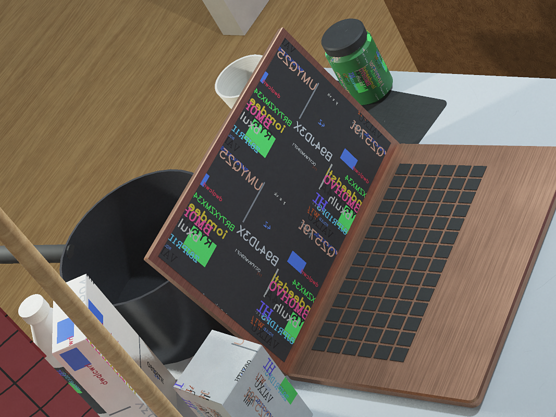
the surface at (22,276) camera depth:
3.04 m
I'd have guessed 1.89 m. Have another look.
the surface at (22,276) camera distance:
3.04 m
